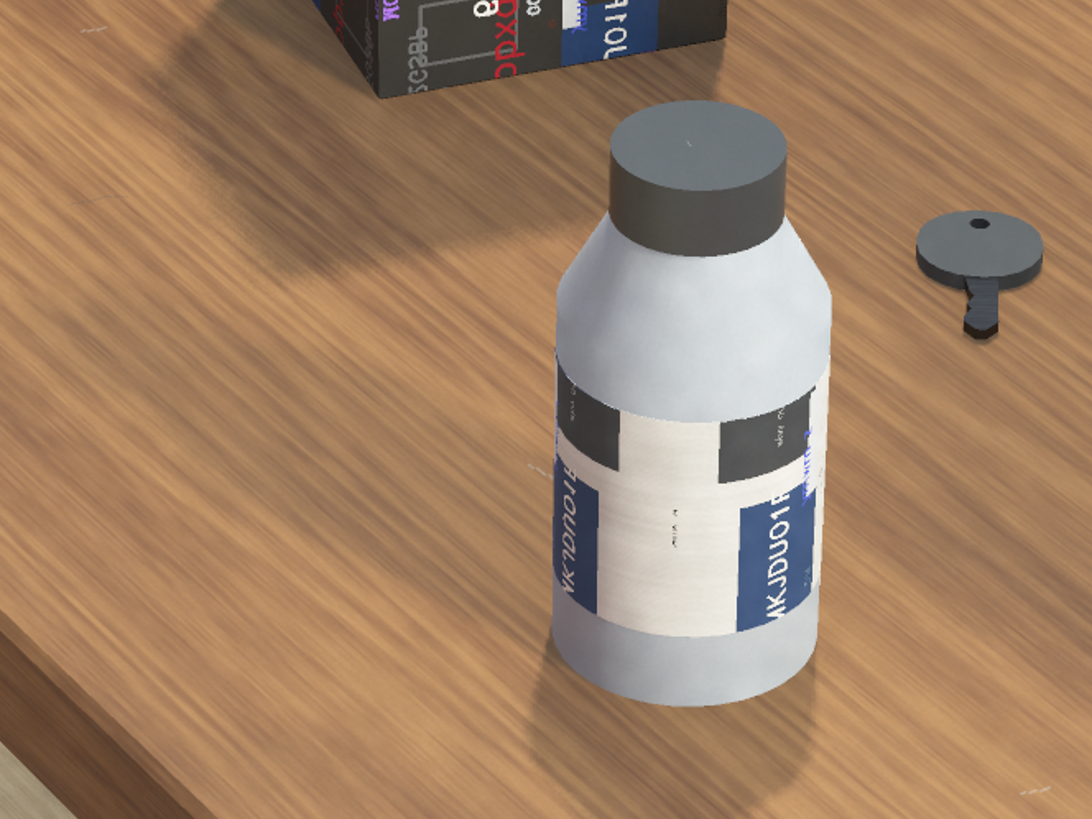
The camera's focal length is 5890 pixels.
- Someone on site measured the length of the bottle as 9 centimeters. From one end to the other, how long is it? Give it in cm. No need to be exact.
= 9
